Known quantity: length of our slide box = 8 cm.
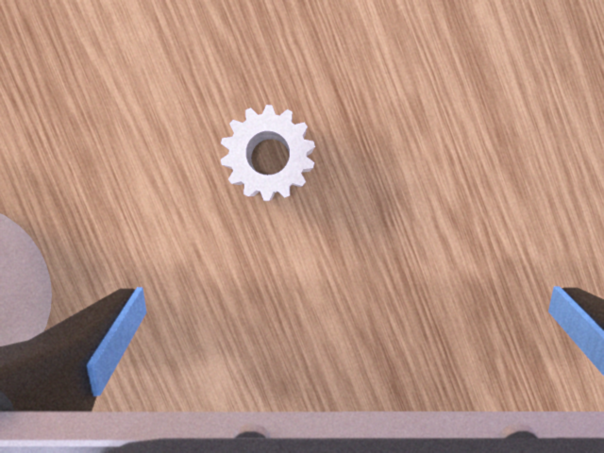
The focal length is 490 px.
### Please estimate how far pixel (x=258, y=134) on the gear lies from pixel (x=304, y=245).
4.1 cm

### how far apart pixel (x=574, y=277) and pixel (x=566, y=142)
4.5 cm

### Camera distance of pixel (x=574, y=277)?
16.2 cm

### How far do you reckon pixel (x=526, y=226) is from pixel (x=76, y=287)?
14.9 cm

